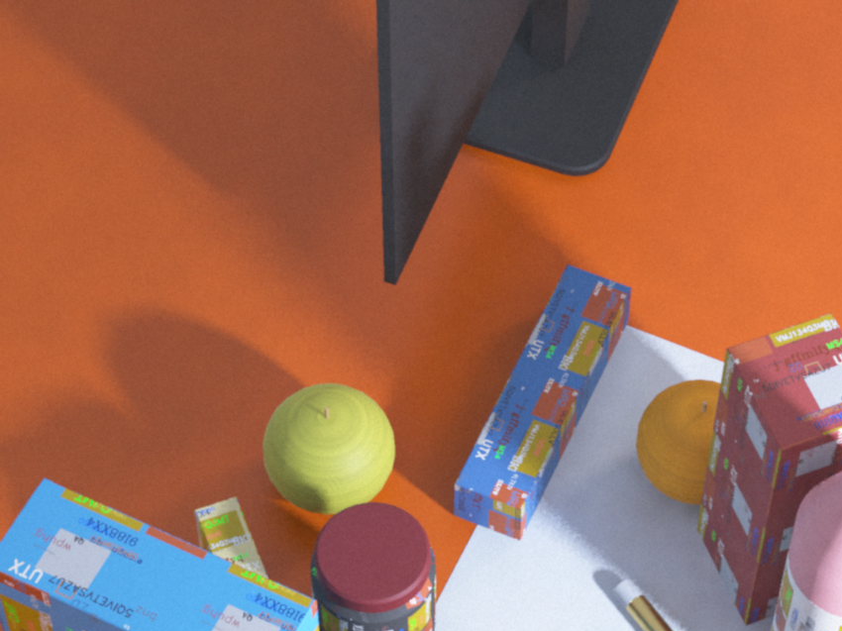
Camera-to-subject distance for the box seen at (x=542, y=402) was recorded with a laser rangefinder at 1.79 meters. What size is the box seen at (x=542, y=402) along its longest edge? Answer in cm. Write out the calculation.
Depth ≈ 179.0 cm (as stated)
Endpoints: (481, 525), (602, 278)
Span in pixels = √((602 - 481)² + (525 - 278)²) = 275 px
Focal length ≈ 2770 px
Actual span = depth · span in pixels / focal length = 179.0 · 275 / 2770 = 17.8 cm
